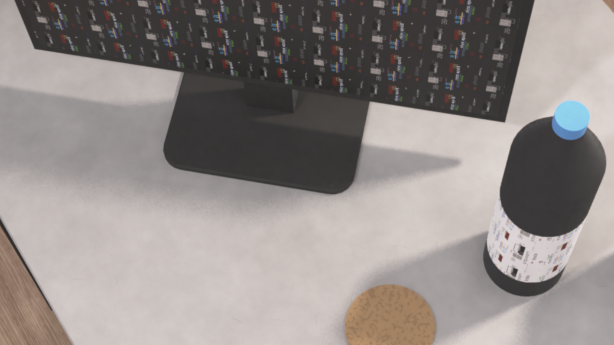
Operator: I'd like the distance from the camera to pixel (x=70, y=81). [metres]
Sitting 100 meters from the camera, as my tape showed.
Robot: I think there's been a mix-up: it looks like 1.434 meters, not 100 meters.
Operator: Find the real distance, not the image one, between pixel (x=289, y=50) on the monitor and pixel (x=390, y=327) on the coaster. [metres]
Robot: approximately 0.309 meters
